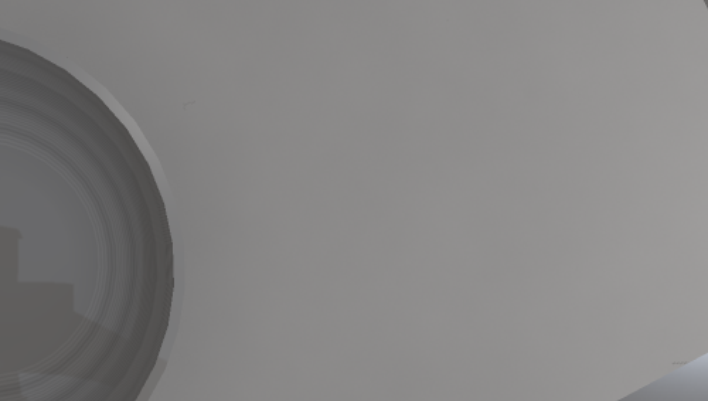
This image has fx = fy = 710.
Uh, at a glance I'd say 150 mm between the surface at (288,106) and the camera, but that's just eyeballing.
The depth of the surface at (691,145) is 235 mm.
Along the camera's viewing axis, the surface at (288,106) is 222 mm out.
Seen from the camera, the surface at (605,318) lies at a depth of 233 mm.
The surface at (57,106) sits 198 mm from the camera.
